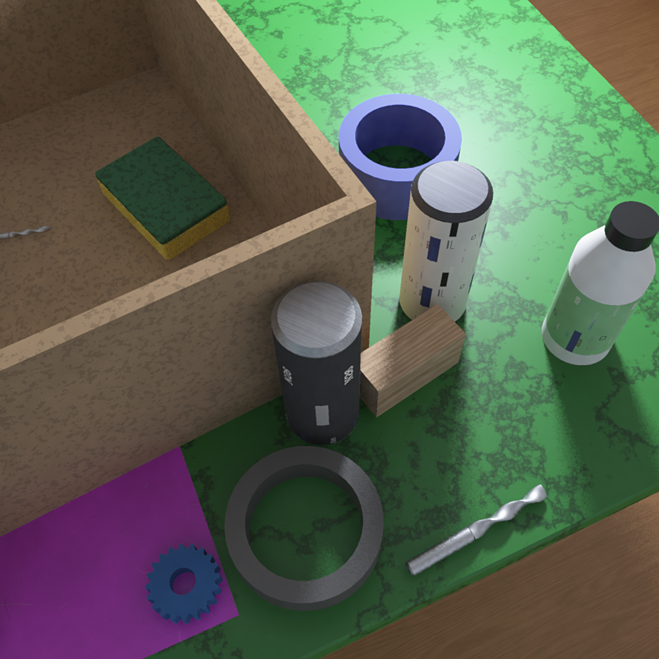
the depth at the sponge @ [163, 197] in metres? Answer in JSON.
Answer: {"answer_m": 0.612}
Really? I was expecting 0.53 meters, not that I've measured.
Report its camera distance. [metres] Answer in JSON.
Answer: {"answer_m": 0.612}
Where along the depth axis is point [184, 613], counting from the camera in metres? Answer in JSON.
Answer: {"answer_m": 0.455}
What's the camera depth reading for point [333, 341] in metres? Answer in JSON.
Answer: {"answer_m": 0.415}
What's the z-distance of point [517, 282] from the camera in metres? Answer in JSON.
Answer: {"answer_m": 0.596}
